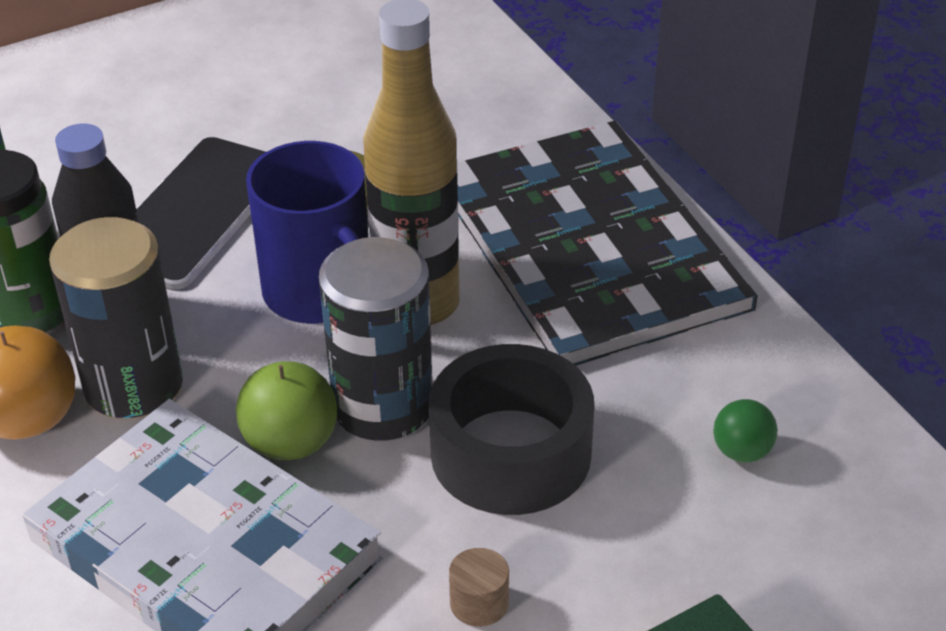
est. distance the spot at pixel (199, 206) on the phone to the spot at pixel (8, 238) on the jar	0.185 m
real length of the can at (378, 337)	0.132 m
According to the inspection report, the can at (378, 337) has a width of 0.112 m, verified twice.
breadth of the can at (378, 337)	0.112 m
